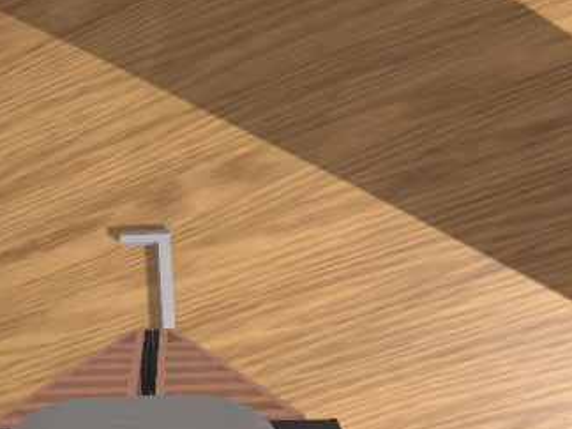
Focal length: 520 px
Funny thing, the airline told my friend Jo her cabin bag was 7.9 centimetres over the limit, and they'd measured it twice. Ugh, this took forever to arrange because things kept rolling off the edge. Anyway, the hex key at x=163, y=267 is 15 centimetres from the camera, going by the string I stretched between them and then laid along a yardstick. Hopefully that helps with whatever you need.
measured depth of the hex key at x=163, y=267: 15 centimetres
